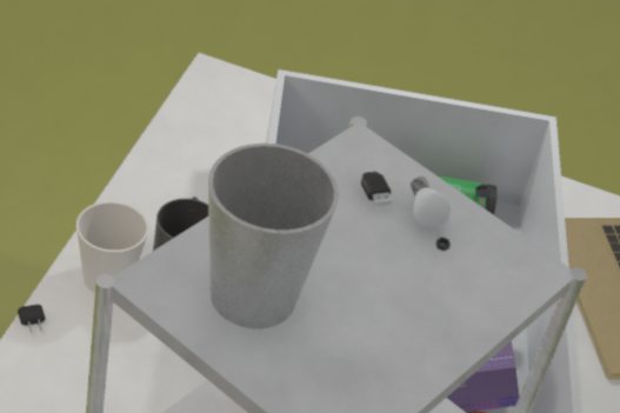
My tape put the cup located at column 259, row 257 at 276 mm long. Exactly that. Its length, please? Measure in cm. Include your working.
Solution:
True size ≈ 27.6 cm (as stated)
So the length is 27.6 cm.
